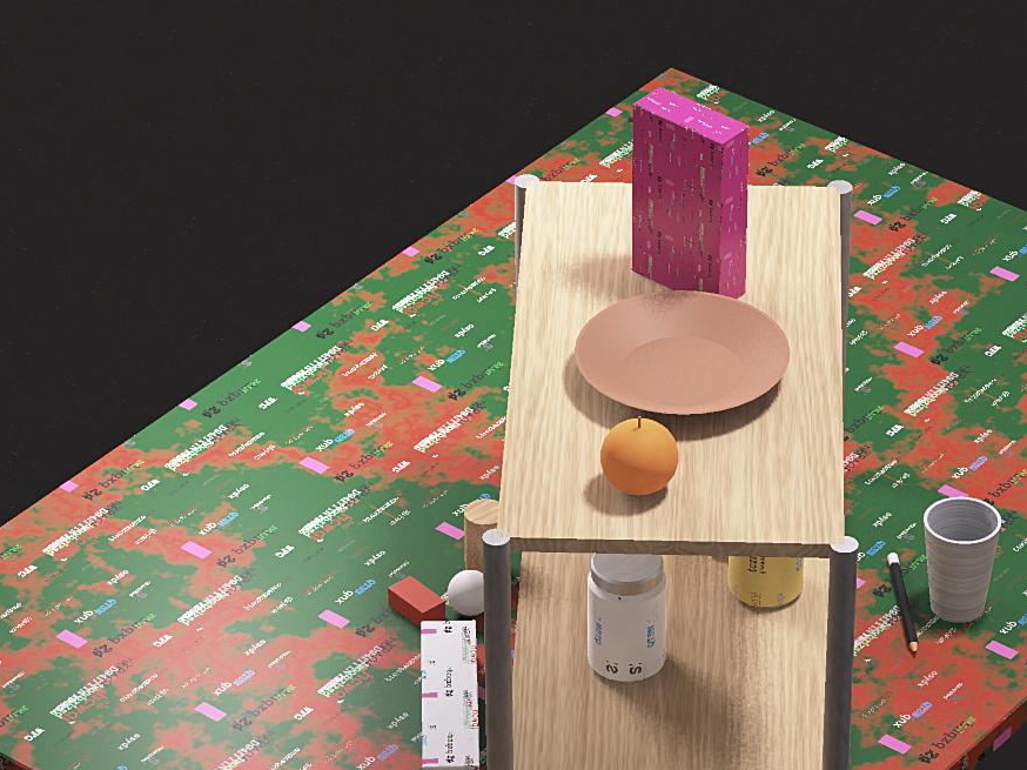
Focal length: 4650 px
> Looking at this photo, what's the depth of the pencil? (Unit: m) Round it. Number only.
4
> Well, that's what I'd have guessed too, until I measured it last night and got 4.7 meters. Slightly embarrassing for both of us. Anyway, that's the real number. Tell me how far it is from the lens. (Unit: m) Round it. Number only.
4.7
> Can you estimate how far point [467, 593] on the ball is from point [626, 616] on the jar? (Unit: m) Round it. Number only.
0.2
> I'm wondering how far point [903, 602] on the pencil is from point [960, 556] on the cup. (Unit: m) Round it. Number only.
0.1
